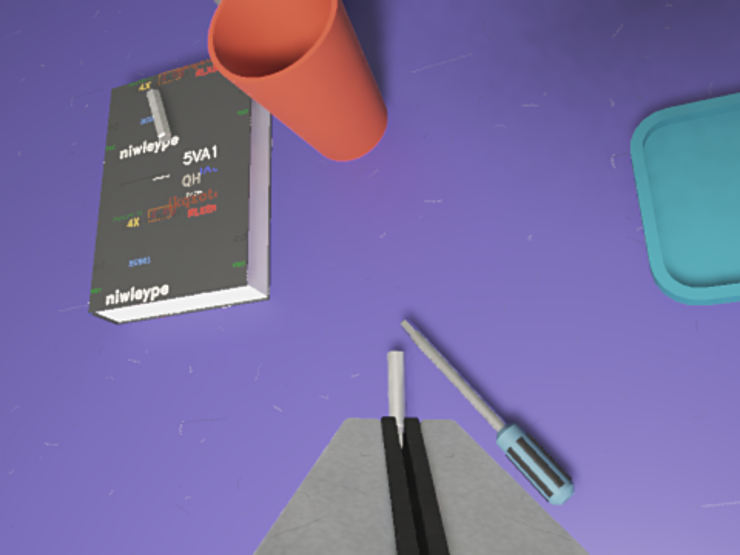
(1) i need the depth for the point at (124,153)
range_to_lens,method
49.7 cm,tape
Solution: You said it's 49.7 cm.
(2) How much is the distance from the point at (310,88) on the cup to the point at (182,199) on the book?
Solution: It comes to 13.5 cm.
